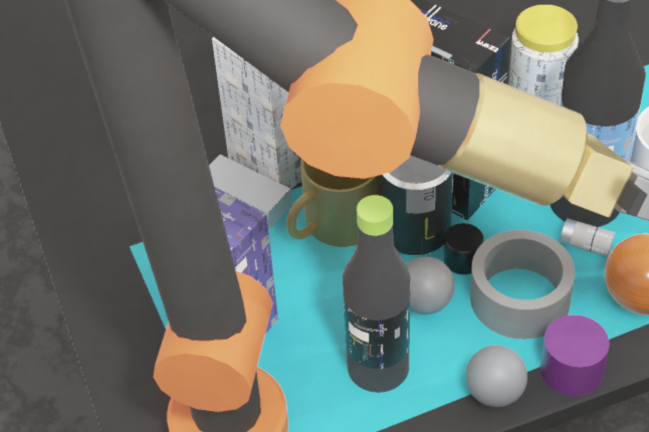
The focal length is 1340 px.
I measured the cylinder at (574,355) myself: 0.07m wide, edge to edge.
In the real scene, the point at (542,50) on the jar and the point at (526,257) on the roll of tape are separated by 0.27m, point to point.
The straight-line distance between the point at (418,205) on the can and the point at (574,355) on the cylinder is 0.26m.
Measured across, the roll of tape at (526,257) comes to 0.12m.
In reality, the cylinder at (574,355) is 0.07m wide.
